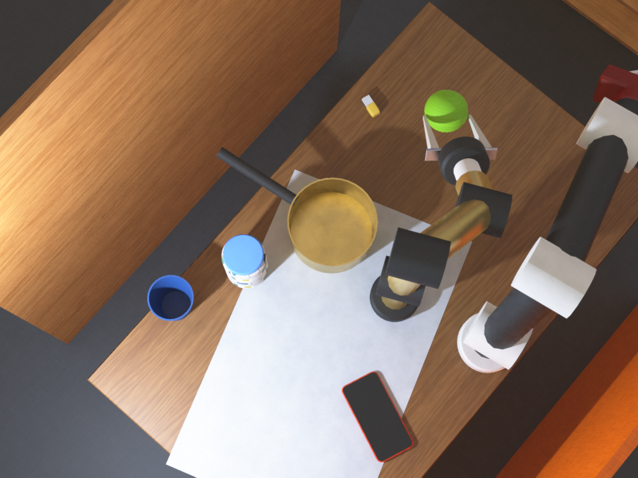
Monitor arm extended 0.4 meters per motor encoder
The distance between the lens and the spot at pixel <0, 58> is 3.1 meters.
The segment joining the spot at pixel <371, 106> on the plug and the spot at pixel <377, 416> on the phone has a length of 0.6 meters.
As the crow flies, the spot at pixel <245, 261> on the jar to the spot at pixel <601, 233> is 0.7 meters.
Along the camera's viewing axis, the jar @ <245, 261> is 2.1 meters out.
